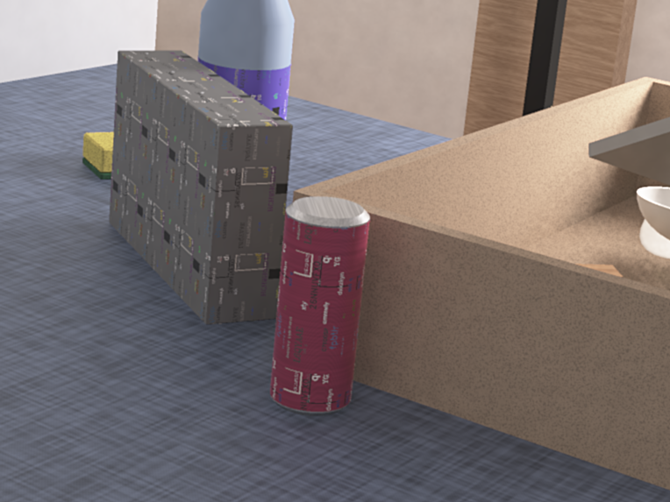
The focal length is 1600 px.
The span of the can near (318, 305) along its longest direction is 140 mm.
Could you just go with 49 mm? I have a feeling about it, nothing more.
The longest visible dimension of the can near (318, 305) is 140 mm.
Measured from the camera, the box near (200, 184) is 1153 mm away.
